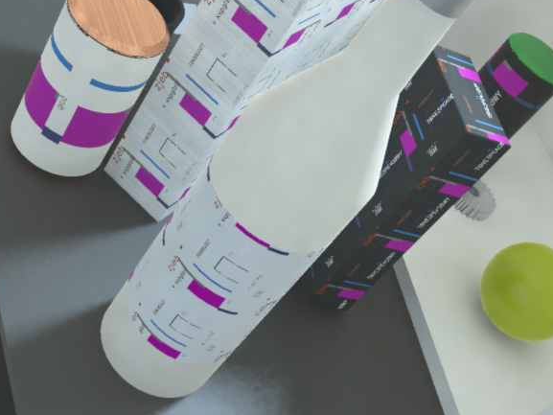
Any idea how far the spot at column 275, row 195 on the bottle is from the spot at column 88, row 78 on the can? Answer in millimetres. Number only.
181
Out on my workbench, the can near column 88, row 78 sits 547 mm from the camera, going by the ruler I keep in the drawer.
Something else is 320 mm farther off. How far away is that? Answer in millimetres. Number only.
867
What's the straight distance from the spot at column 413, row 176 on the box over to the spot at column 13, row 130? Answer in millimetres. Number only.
278
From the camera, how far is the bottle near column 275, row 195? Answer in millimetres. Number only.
420
